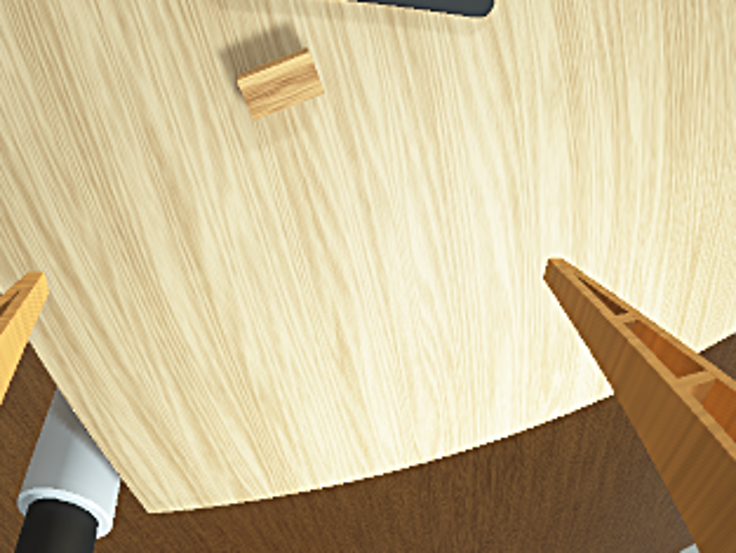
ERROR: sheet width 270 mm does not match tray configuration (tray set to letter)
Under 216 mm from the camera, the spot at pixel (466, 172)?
no
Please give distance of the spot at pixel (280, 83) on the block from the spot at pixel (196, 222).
That's roughly 99 mm.
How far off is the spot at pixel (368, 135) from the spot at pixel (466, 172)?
approx 67 mm
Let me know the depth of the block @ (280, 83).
Looks like 260 mm.
